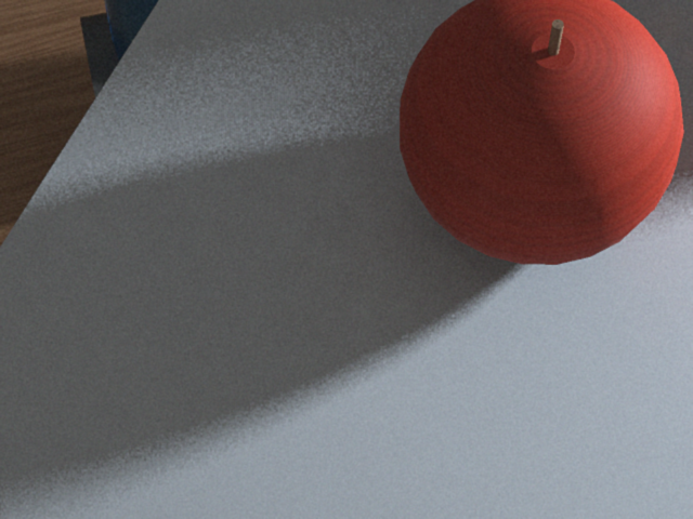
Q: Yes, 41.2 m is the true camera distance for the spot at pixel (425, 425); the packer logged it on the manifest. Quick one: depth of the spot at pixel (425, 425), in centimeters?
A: I think there's been a mix-up: it looks like 41.2 cm, not 41.2 m.
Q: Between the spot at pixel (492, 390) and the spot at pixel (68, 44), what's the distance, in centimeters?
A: around 87.1 cm
